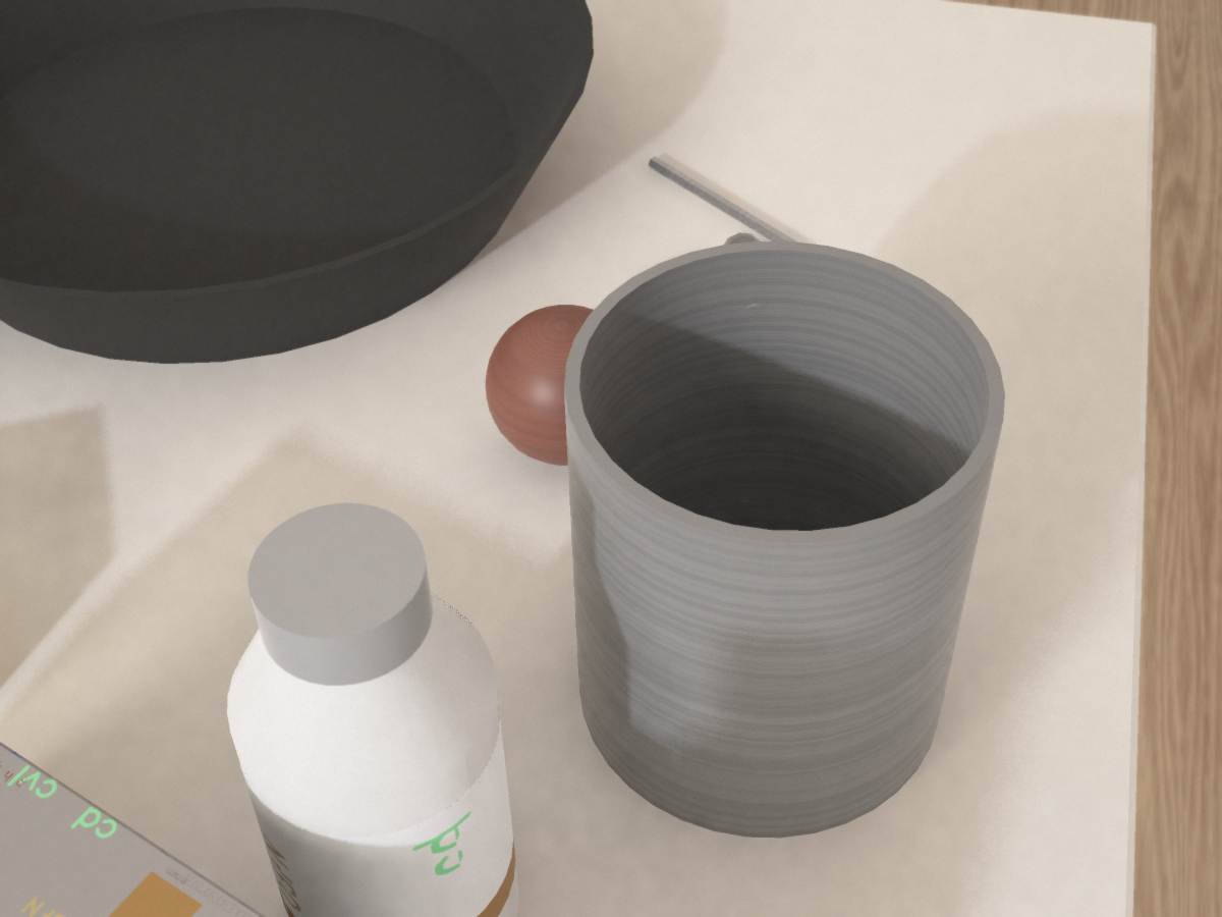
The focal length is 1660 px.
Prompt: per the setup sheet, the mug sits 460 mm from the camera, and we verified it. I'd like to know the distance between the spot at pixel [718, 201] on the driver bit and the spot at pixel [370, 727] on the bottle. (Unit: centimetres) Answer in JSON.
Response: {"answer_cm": 32.9}

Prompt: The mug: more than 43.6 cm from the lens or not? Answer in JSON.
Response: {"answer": true}

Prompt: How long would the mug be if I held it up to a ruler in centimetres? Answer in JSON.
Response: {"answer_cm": 15.1}

